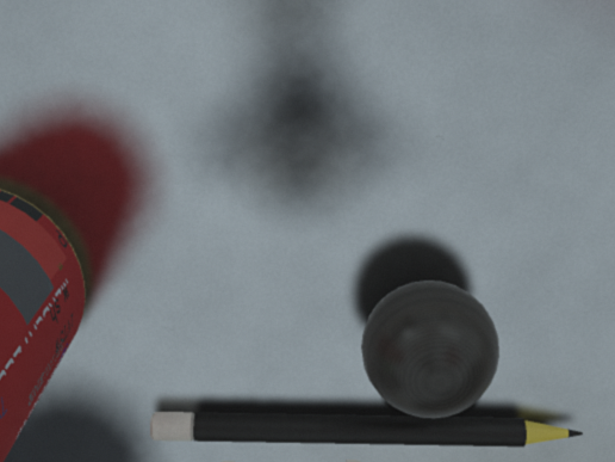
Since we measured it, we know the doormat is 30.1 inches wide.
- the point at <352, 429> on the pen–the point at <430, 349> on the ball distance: 2.2 inches
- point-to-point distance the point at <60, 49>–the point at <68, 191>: 1.6 inches
